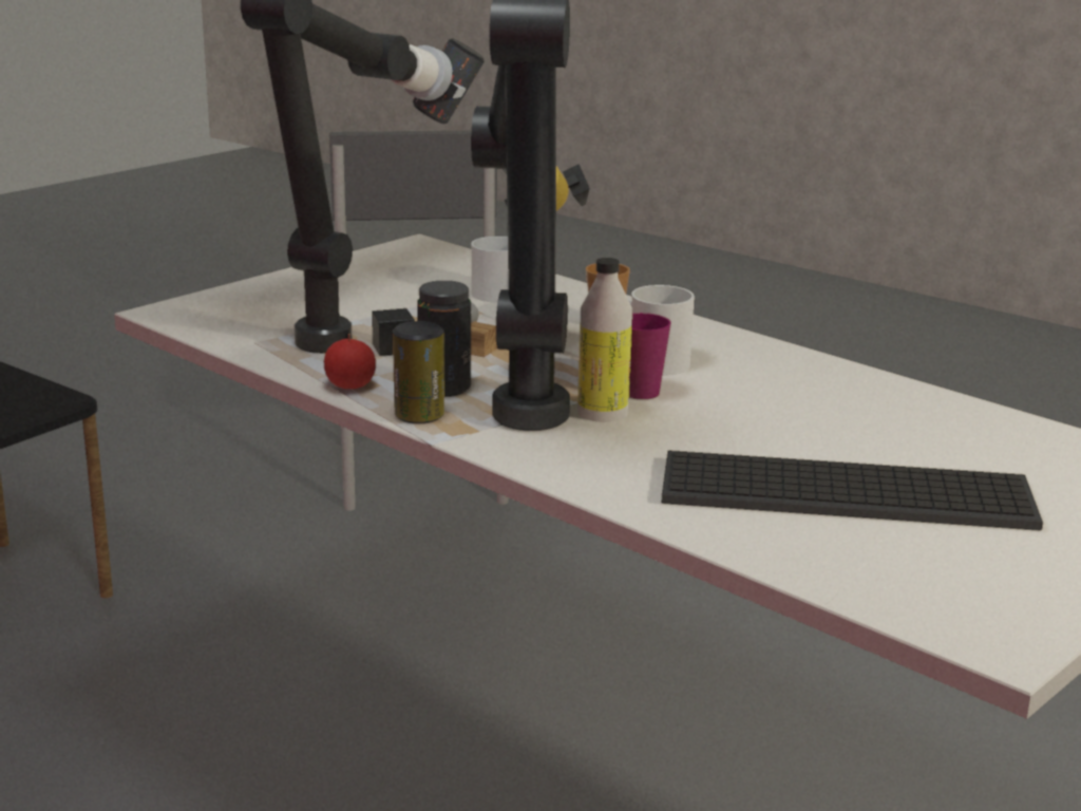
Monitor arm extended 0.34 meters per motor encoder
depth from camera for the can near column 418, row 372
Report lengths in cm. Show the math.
Actual span ~ 6.4 cm
Edges: (394, 372), (443, 372)
Span in pixels = 443 - 394 = 49 px
Focal length ~ 1560 px
Distance = focal length * actual span / span in pixels = 1560 * 6.4 / 49 = 203.8 cm
